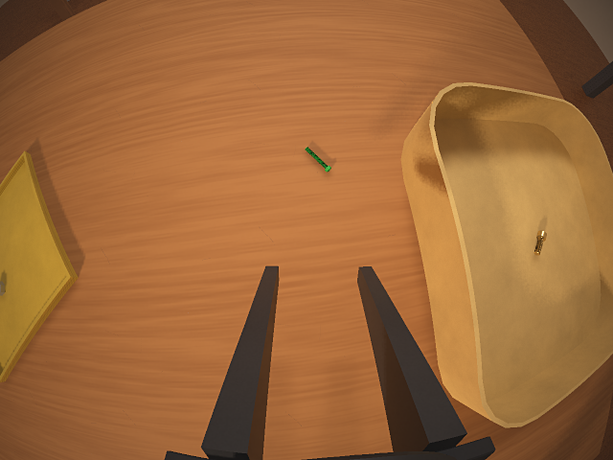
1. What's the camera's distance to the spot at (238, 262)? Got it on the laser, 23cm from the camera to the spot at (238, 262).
23cm.
